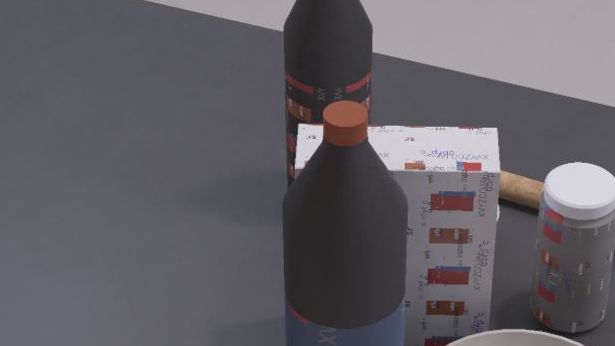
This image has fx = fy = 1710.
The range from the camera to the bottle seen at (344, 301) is 119 centimeters.
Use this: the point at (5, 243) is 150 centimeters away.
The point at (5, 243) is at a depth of 150 centimeters.
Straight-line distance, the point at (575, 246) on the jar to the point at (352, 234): 26.9 centimeters.
